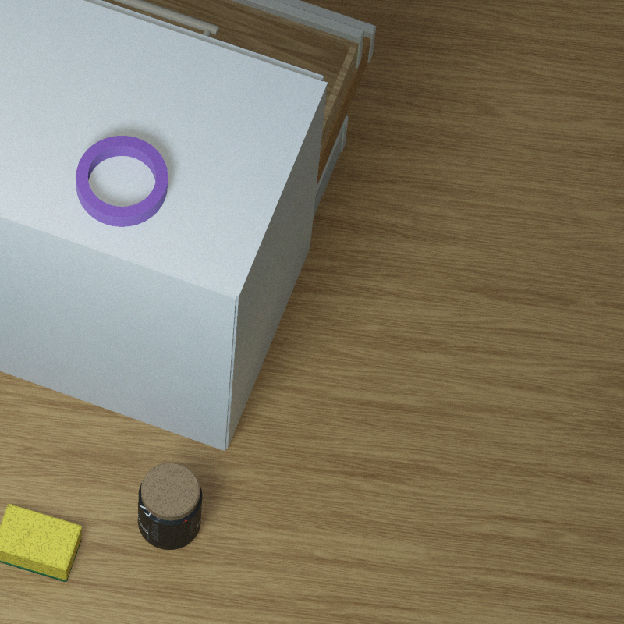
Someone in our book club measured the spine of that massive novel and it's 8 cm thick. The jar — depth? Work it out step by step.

Physical span ≈ 7.4 cm
Edge pixels: (138, 506), (201, 506)
Apparent span = 201 - 138 = 63 px
Focal length ≈ 4080 px
Distance from the camera = focal length · physical span / apparent span = 4080 · 7.4 / 63 = 479.2 cm
